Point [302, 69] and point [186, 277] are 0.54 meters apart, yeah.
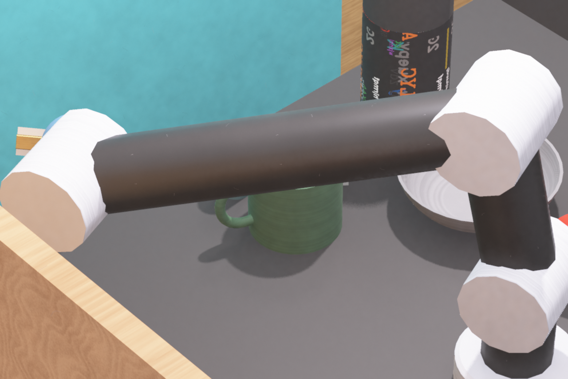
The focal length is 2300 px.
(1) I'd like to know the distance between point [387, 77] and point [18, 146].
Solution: roughly 0.32 meters
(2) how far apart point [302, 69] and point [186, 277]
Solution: 0.54 meters
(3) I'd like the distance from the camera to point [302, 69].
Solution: roughly 2.3 meters
